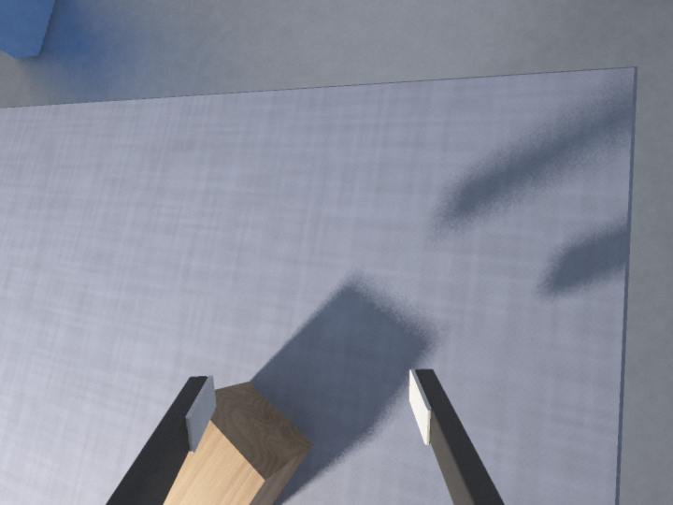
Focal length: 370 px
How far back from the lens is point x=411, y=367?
~17.8 centimeters
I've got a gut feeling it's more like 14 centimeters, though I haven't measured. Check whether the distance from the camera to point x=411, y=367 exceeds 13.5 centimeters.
yes
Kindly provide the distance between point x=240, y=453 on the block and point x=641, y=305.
~98.6 centimeters
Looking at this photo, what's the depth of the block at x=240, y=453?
~14.7 centimeters
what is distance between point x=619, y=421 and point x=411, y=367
~8.4 centimeters
